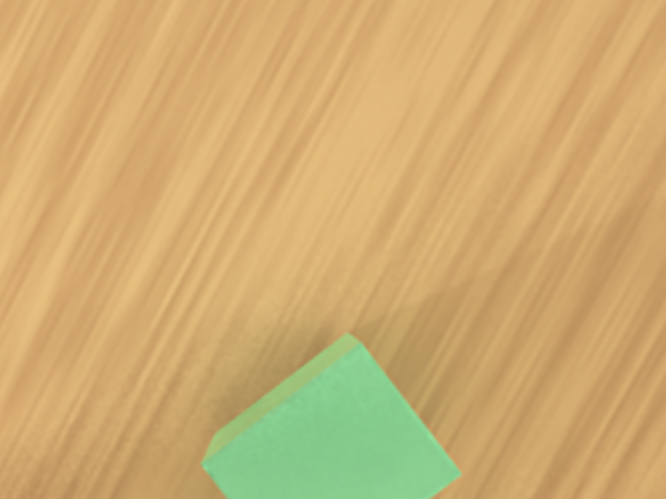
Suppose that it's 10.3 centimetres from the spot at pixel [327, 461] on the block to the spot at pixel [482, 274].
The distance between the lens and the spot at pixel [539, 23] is 34.7 centimetres.
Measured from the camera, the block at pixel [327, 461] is 27.6 centimetres away.
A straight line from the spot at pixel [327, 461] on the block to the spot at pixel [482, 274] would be 10.3 centimetres long.
